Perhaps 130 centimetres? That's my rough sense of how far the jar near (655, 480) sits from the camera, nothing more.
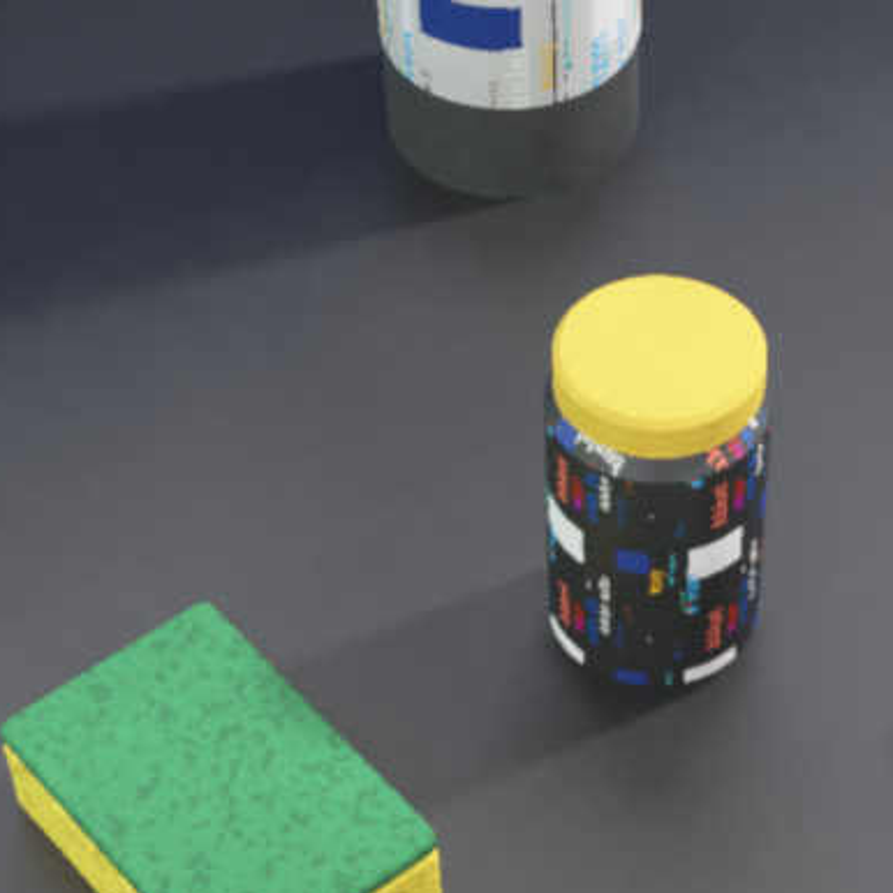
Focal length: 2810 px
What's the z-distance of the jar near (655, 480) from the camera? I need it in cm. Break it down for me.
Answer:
True span ~ 6.0 cm
Endpoints: (547, 481), (766, 481)
Span in pixels = 766 - 547 = 219 px
Distance = focal length * true span / span in pixels = 2810 * 6.0 / 219 = 77.0 cm
